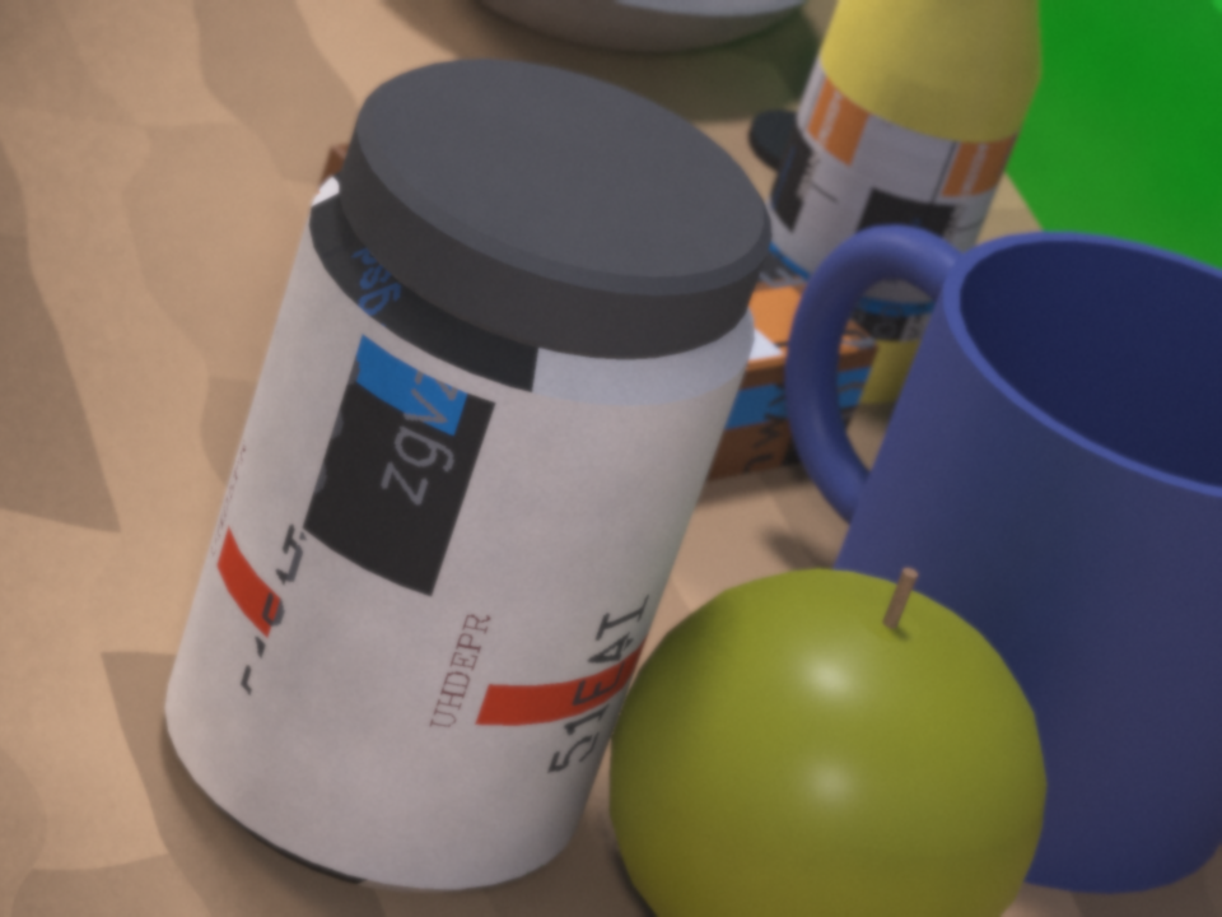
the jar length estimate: 134 mm
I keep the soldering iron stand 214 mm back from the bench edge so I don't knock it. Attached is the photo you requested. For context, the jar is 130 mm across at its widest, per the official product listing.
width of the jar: 130 mm
